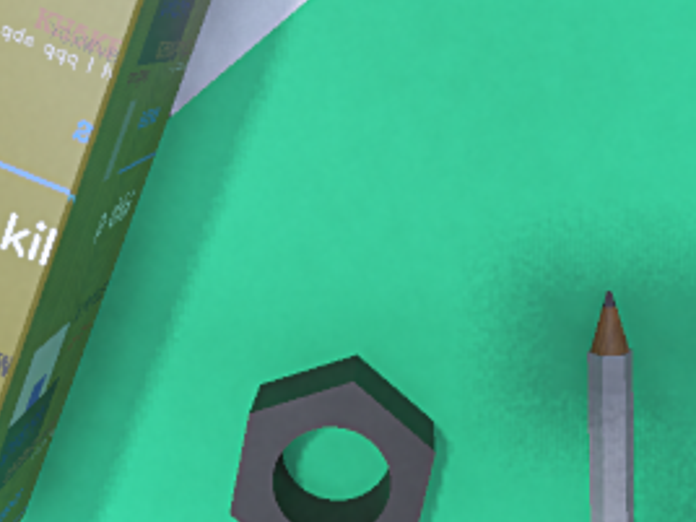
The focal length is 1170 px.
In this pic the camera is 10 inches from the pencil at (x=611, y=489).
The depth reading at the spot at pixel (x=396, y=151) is 10 inches.
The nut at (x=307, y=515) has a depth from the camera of 10 inches.
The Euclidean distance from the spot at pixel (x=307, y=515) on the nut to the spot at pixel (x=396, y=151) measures 3 inches.
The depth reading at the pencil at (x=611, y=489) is 10 inches.
